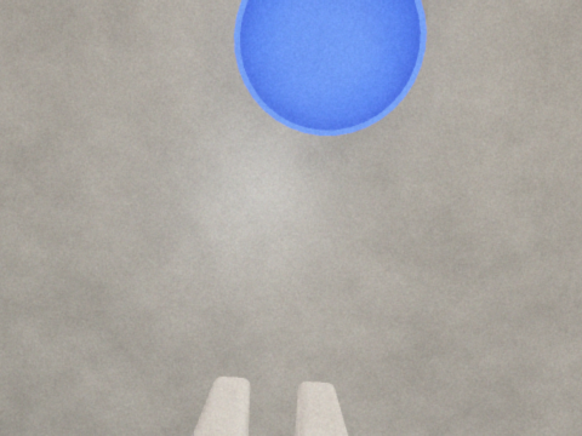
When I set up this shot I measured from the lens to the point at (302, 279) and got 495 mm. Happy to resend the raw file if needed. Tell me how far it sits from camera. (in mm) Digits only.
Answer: 495
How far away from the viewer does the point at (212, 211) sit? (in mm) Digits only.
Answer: 475
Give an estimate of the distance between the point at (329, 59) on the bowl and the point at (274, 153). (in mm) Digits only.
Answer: 80
